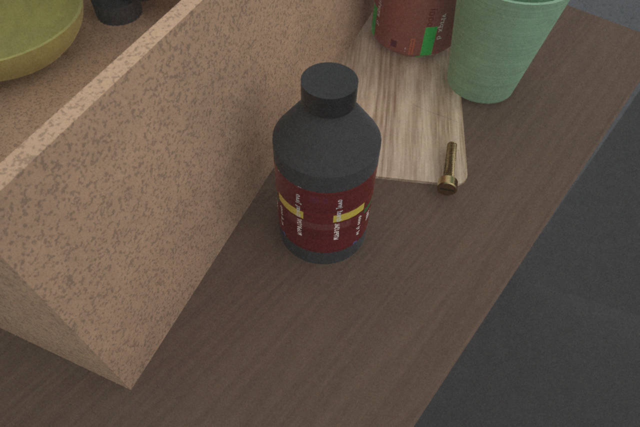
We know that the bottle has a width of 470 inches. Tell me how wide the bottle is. I think there's been a mix-up: it looks like 2.3 inches, not 470 inches.
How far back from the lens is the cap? 19.2 inches
